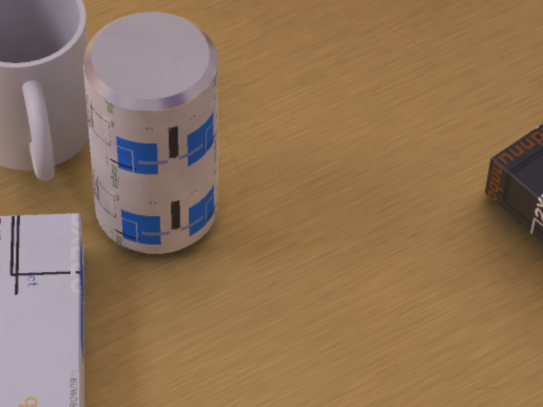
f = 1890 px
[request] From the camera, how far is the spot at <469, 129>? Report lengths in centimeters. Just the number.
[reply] 106.1
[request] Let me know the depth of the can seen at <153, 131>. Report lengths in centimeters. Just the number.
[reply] 91.9
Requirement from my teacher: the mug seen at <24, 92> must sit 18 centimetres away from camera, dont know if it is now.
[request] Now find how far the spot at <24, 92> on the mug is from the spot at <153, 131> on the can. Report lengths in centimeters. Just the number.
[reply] 9.3
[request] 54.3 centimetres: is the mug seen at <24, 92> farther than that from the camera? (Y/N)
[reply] Y
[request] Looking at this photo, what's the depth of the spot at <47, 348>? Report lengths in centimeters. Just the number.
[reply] 92.3
